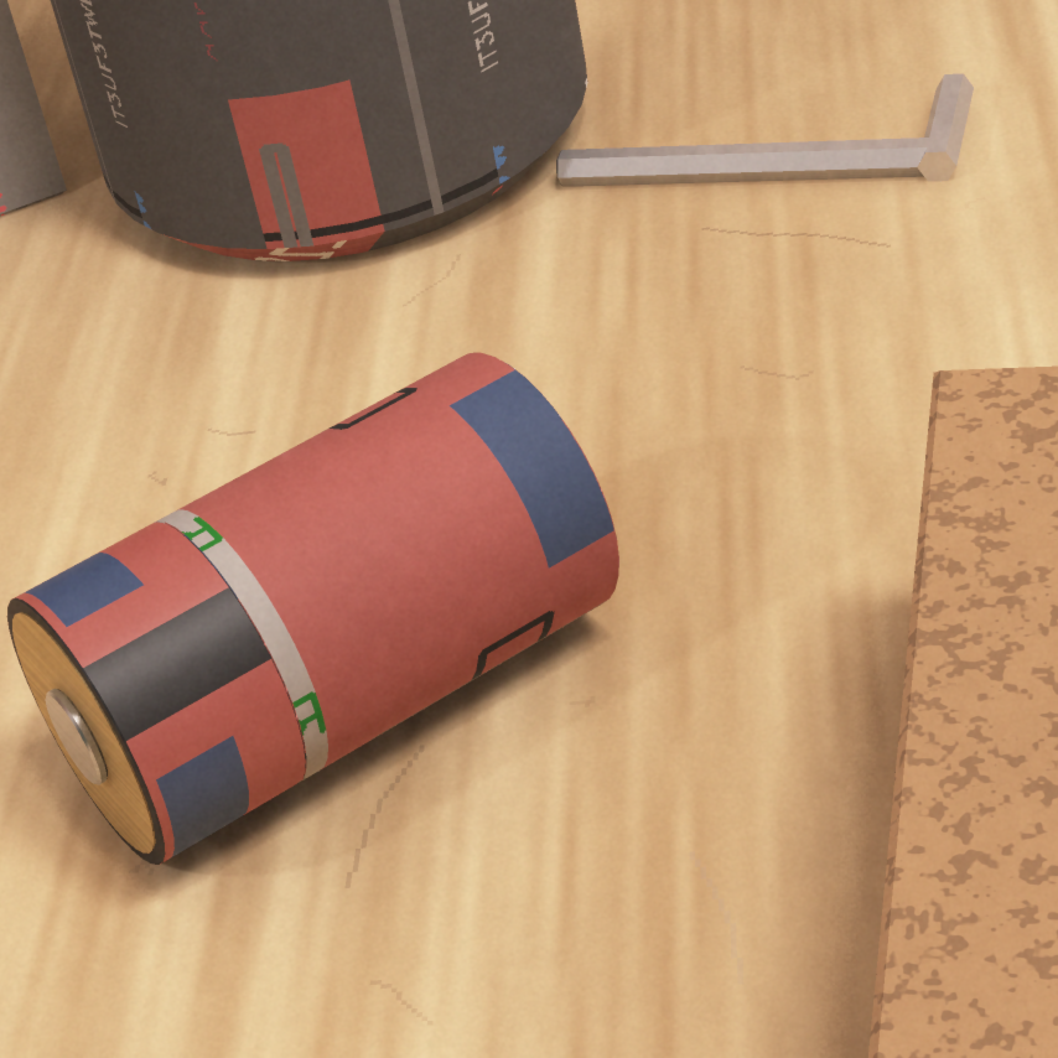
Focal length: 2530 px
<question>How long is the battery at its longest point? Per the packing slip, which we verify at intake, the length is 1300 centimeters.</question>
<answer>I think there's been a mix-up: it looks like 6.6 centimeters, not 1300 centimeters.</answer>
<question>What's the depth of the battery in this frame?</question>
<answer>That's 26.7 centimeters.</answer>
